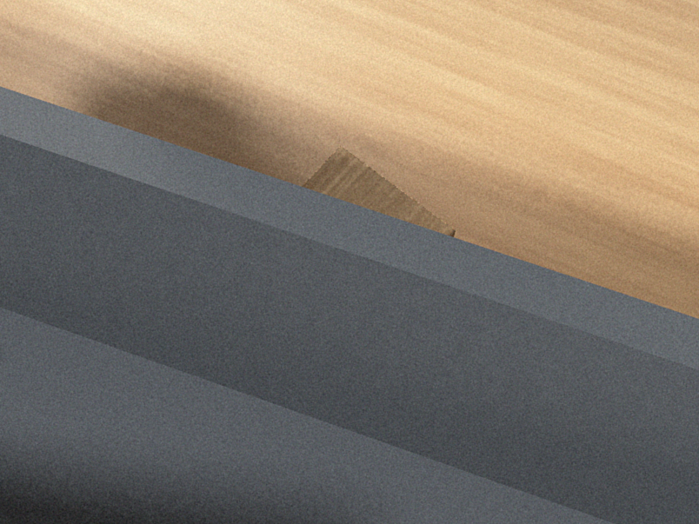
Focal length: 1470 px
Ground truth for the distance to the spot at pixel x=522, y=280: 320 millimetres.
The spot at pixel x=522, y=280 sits 320 millimetres from the camera.
